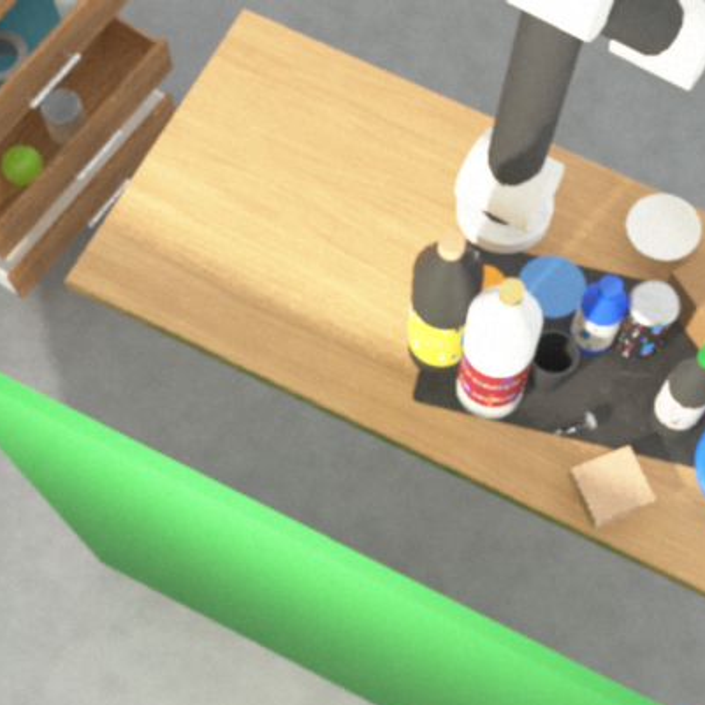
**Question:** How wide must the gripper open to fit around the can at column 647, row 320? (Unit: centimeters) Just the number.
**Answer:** 6

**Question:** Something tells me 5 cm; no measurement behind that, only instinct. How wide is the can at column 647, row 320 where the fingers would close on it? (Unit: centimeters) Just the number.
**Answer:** 6

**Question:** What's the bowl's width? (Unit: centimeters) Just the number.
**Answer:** 10

